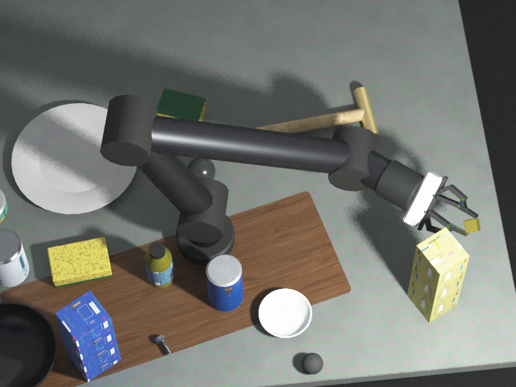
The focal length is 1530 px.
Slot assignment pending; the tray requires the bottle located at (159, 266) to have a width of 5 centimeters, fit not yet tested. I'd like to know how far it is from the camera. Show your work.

True span ≈ 5.0 cm
Edge pixels: (146, 267), (172, 262)
Span in pixels = √((172 - 146)² + (267 - 262)²) = 26 px
Distance = focal length · true span / span in pixels = 1530 · 5.0 / 26 = 294.2 cm
